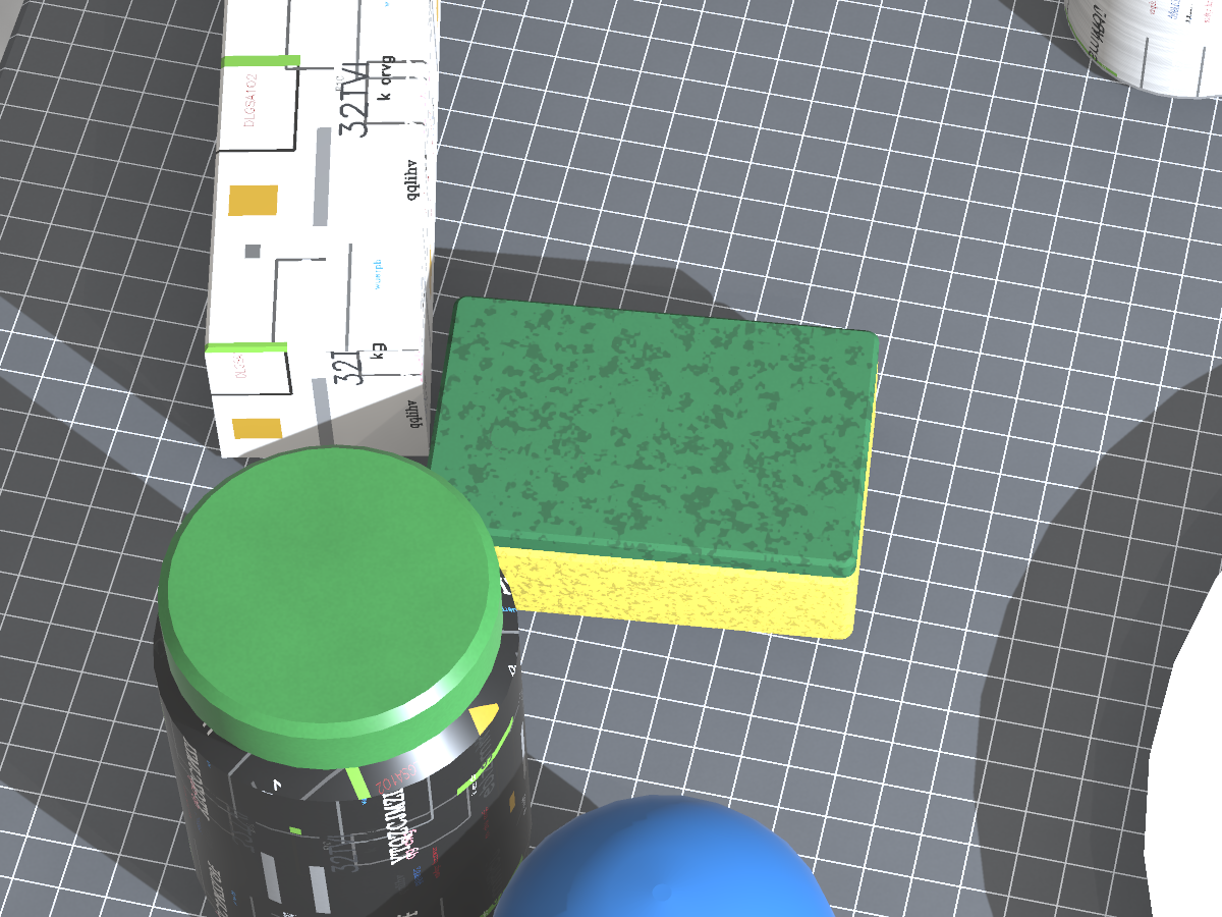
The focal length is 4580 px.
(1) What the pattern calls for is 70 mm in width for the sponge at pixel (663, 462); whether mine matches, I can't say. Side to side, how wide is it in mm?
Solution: 87 millimeters
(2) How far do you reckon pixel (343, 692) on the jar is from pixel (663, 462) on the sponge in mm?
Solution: 124 millimeters
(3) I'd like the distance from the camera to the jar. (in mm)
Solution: 802 millimeters
